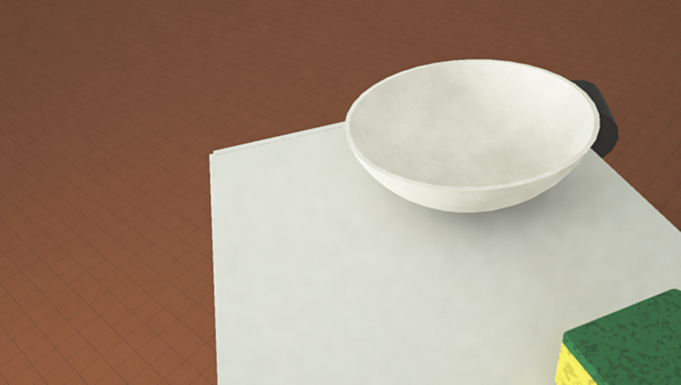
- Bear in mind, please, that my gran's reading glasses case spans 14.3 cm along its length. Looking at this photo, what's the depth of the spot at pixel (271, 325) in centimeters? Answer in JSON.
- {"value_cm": 29.9}
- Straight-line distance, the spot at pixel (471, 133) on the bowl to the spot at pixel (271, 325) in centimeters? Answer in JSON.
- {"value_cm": 20.6}
